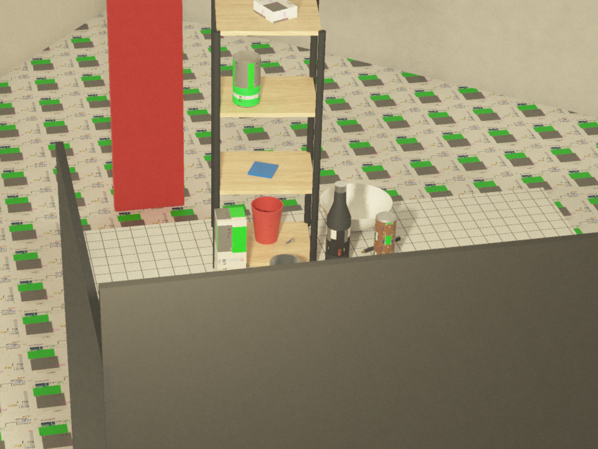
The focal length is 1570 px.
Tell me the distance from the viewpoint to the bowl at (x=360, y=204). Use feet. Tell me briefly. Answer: Around 13.6 feet.
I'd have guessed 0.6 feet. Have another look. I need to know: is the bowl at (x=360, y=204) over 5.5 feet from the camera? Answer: yes
